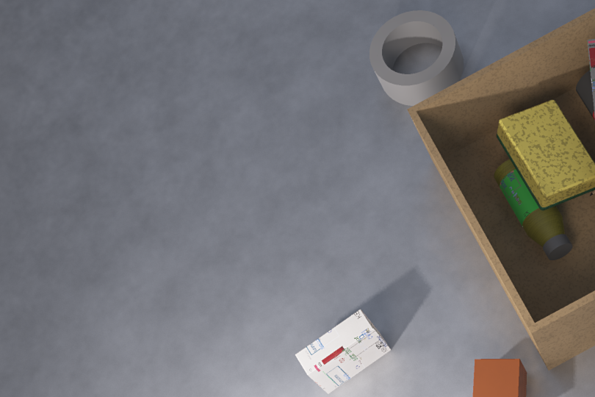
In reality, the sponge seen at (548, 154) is 8 cm wide.
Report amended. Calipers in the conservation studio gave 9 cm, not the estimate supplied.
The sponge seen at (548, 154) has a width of 9 cm.
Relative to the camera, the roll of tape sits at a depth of 165 cm.
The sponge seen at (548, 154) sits 144 cm from the camera.
